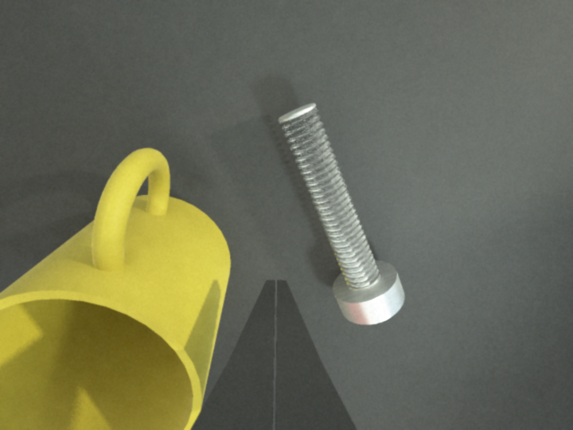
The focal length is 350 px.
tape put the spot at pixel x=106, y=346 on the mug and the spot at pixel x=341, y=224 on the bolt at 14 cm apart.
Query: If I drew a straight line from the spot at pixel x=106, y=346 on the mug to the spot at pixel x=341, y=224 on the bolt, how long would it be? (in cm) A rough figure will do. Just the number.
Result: 14
